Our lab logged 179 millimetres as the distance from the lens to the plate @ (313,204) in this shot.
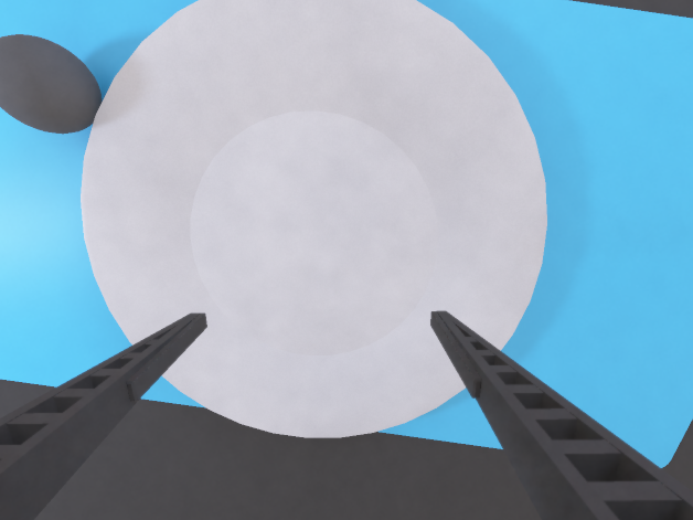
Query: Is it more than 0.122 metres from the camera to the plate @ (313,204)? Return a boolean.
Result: True
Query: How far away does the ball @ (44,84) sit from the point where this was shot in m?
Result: 0.137
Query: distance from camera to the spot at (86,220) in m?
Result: 0.173
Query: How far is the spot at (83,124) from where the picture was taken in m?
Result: 0.157
